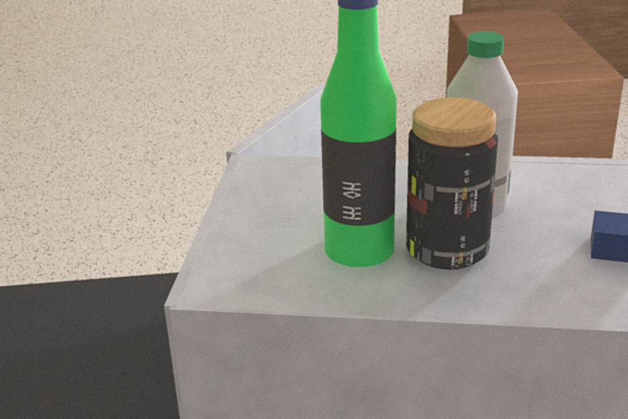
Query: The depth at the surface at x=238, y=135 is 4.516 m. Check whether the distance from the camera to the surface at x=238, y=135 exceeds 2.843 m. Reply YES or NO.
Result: YES.
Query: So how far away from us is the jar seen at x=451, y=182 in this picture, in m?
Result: 0.893
